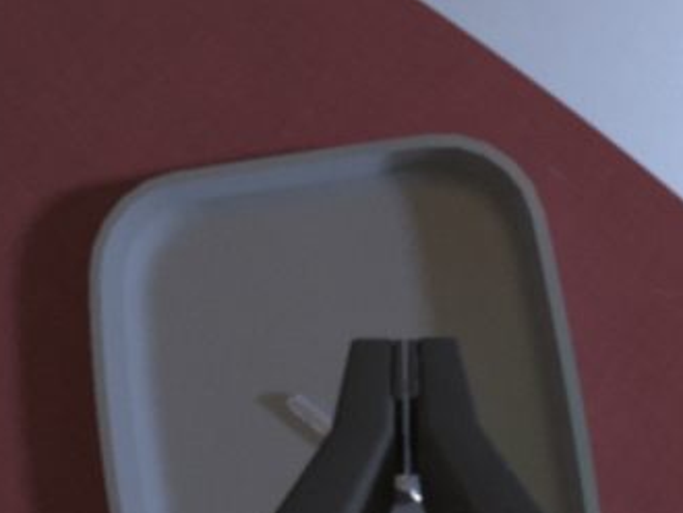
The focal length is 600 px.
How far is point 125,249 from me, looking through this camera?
266 mm.
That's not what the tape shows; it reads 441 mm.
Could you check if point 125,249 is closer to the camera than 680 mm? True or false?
True.
